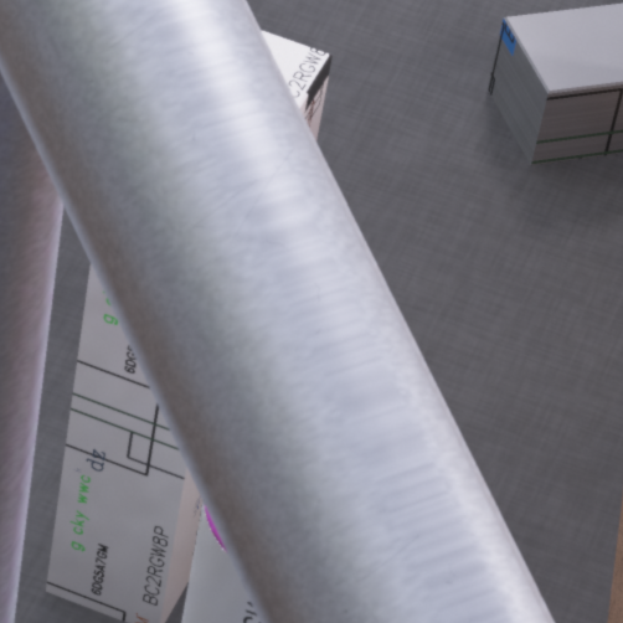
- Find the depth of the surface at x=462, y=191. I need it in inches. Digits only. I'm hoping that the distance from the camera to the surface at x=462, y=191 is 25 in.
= 54
